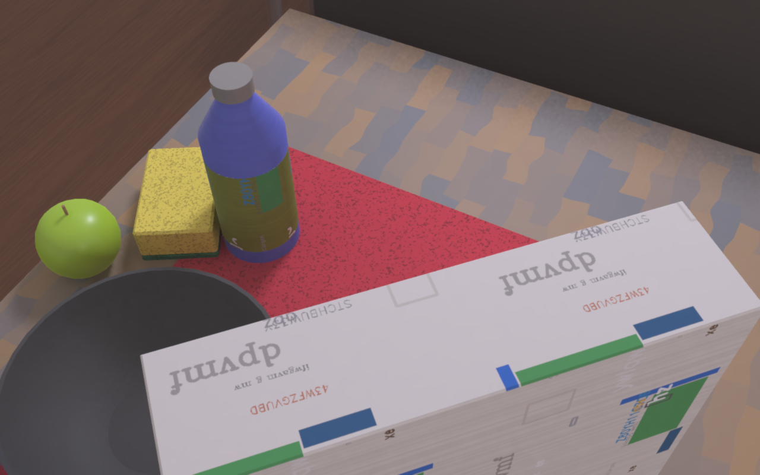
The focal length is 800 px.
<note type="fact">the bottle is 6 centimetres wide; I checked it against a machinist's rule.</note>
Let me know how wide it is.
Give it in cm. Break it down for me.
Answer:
Real size: about 6.0 cm (given)
No estimate is needed, so the answer is 6.0 cm.
